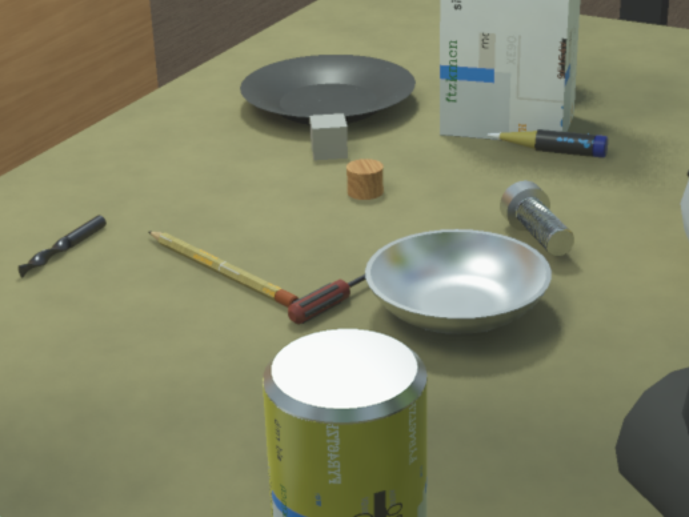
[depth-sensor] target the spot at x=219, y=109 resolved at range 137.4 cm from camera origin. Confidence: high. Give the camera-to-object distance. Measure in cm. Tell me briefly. 137.4 cm.
